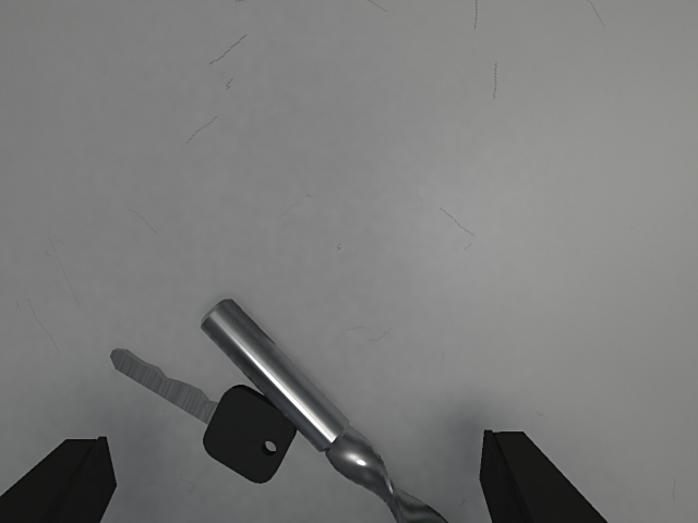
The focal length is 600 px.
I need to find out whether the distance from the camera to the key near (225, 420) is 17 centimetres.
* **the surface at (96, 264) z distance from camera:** 16 centimetres
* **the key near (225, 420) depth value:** 16 centimetres
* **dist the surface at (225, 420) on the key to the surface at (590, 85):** 12 centimetres
